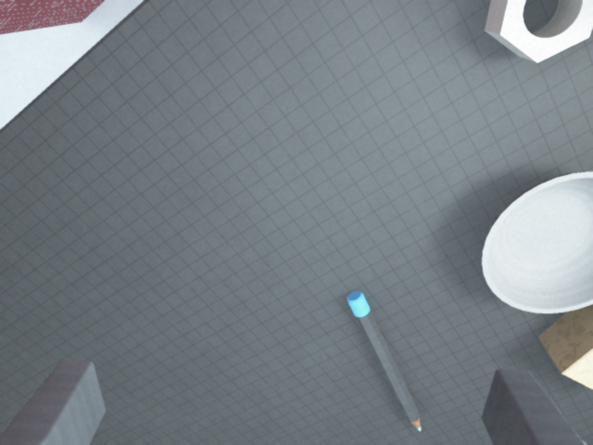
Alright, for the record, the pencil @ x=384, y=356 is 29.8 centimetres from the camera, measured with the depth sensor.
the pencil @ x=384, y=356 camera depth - 29.8 centimetres
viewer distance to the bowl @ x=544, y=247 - 25.9 centimetres
